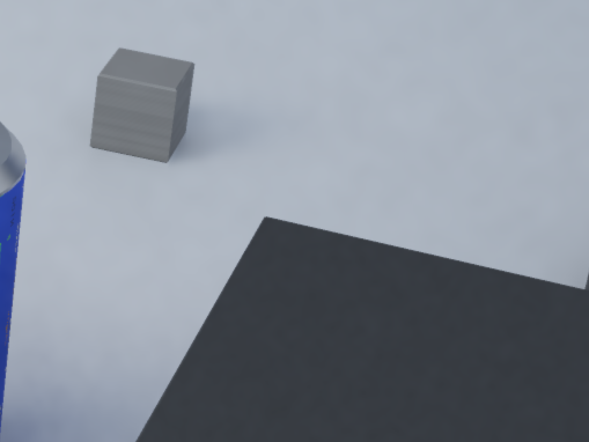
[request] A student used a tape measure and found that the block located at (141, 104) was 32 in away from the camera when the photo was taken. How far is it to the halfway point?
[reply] 16 in.
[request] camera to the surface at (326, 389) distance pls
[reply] 19.1 in.
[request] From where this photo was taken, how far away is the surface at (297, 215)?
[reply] 31.4 in.
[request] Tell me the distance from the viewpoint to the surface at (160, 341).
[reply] 27.3 in.
